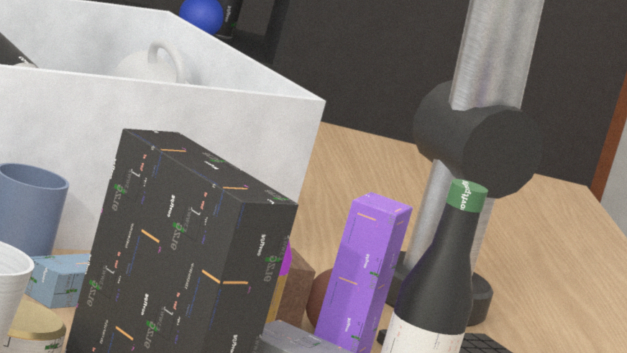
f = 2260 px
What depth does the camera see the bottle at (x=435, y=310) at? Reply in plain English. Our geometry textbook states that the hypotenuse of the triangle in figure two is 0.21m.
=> The camera sees the bottle at (x=435, y=310) at a depth of 1.79m.
